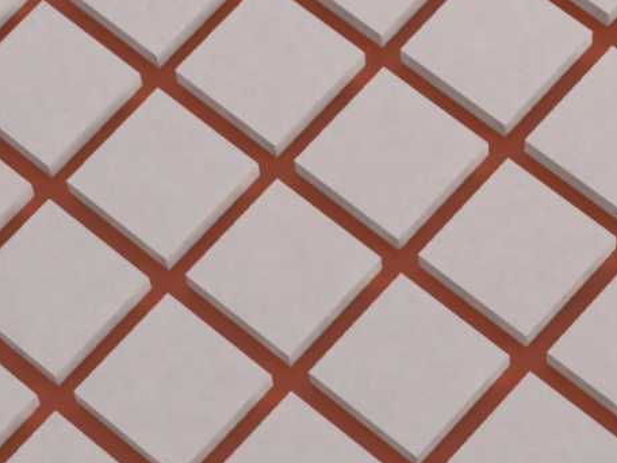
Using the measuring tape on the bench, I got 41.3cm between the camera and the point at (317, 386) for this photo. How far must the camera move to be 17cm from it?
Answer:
It works out to 24.3cm.
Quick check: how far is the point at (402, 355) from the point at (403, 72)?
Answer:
I get 4.8cm.
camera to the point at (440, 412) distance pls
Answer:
The camera is 40.7cm from the point at (440, 412).
